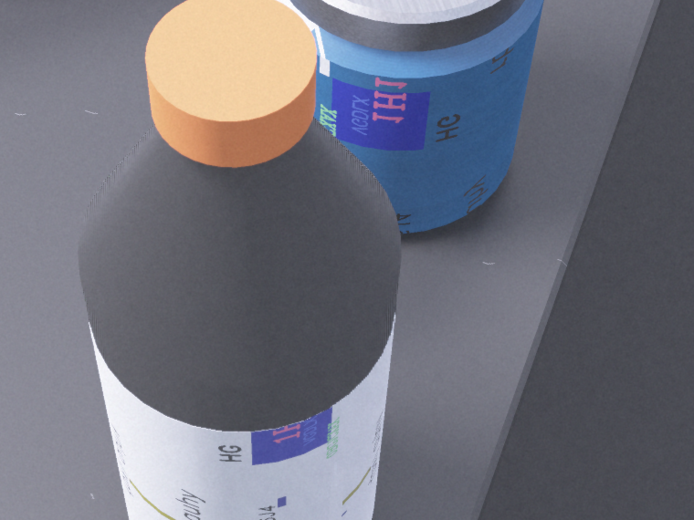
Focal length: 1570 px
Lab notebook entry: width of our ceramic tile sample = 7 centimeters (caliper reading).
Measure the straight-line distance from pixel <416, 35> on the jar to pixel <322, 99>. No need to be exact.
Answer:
about 4 centimeters
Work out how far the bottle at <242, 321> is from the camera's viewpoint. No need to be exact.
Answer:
about 30 centimeters
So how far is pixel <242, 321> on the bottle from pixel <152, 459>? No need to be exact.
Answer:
about 6 centimeters
